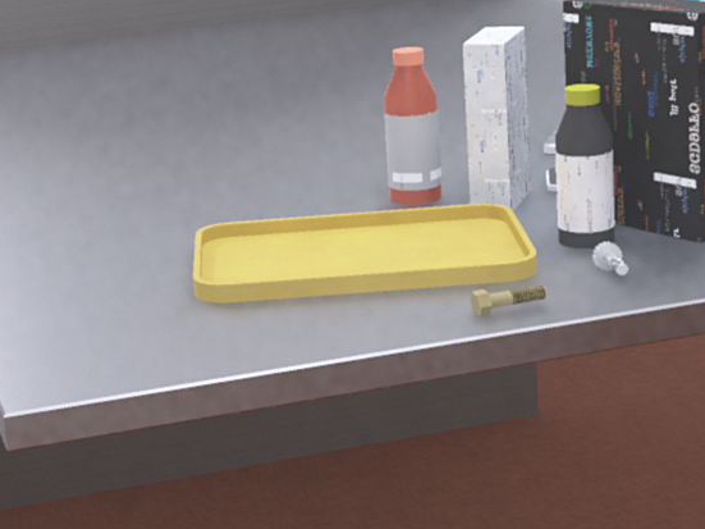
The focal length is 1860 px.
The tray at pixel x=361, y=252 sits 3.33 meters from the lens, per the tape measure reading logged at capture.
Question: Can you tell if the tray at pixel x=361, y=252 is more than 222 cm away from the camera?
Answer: yes

